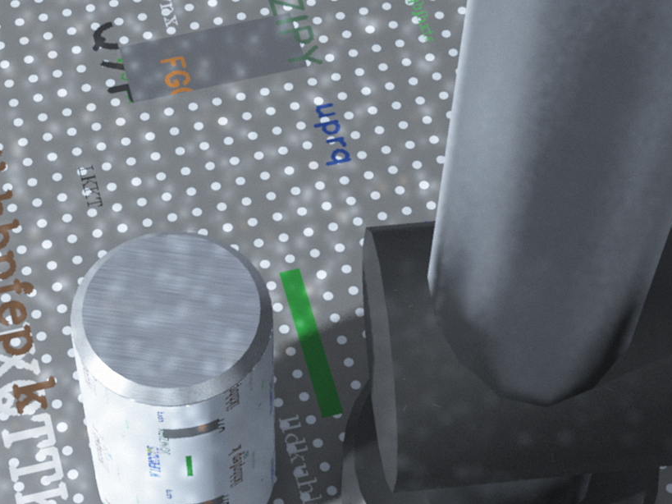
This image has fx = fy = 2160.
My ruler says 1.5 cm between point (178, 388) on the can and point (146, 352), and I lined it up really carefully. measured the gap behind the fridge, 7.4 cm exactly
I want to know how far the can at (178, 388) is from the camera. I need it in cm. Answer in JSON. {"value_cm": 61.2}
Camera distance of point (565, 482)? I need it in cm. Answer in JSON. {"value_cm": 65}
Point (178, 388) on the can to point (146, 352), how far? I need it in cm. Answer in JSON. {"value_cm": 1.5}
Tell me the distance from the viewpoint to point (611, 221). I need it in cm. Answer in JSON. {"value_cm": 50.2}
